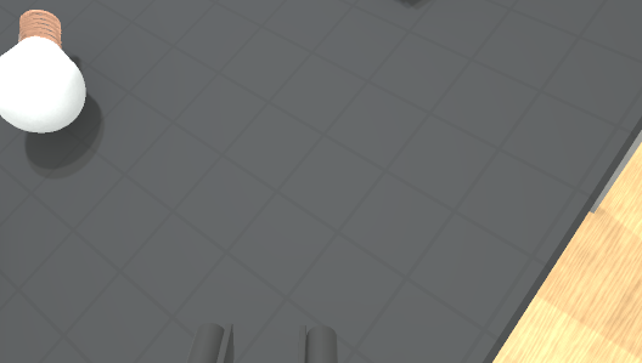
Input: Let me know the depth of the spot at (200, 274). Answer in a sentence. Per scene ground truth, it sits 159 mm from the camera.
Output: It's 159 mm.
